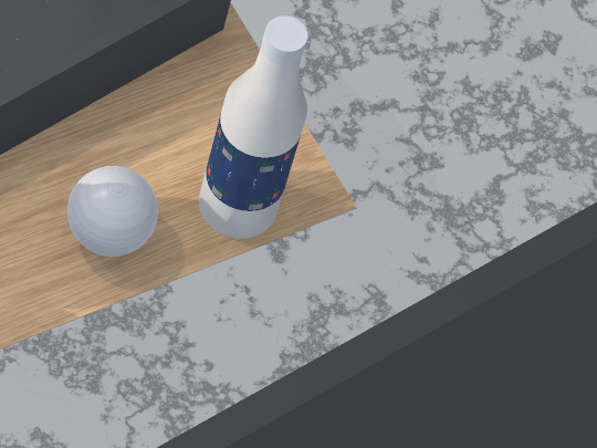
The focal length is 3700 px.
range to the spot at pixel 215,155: 2.7 metres
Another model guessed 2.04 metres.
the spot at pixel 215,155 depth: 2.7 metres
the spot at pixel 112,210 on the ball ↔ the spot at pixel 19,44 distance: 0.2 metres
